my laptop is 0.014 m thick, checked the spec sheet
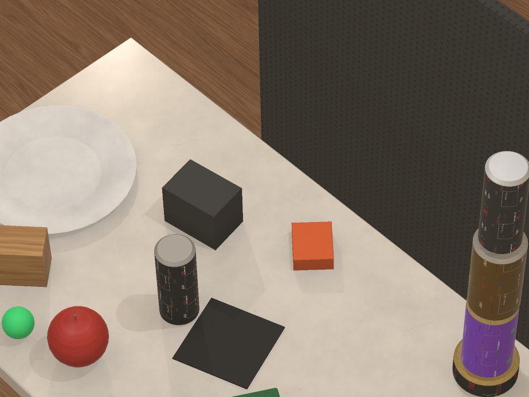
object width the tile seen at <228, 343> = 0.11 m
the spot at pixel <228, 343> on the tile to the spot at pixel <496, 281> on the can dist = 0.41 m
